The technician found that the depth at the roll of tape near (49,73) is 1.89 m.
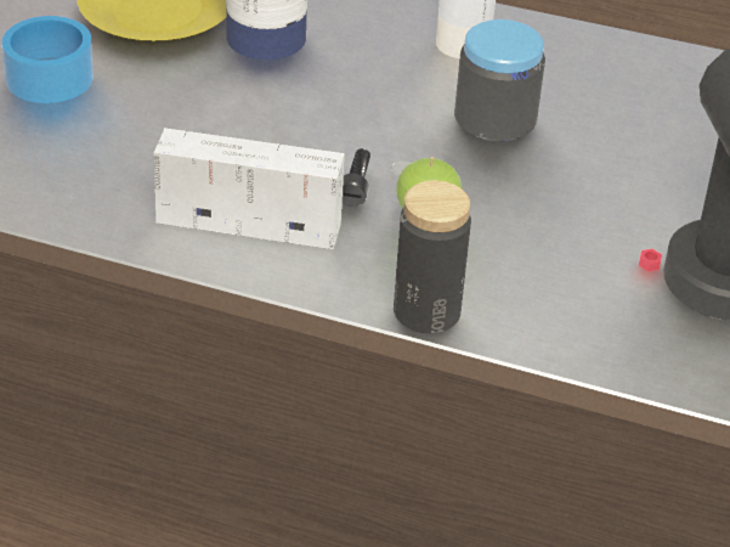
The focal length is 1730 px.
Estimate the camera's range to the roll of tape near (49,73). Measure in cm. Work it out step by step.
Depth ≈ 189.0 cm (as stated)
There's nothing to calculate: the depth is 189.0 cm.
